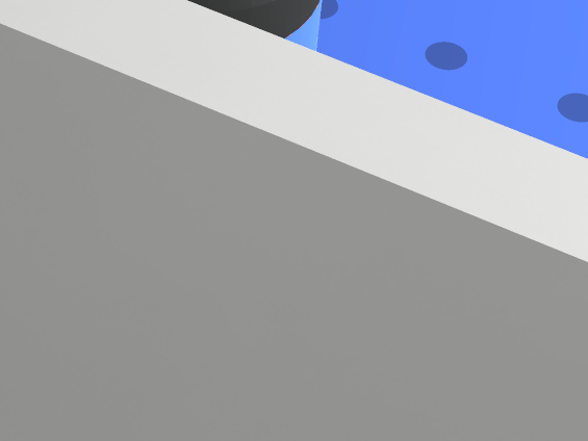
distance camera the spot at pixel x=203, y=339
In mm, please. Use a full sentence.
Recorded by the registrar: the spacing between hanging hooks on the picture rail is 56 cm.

The range from the camera to the spot at pixel x=203, y=339 is 544 mm.

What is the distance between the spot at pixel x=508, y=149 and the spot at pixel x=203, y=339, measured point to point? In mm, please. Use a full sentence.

Taking depth into account, the spot at pixel x=508, y=149 and the spot at pixel x=203, y=339 are 64 mm apart.

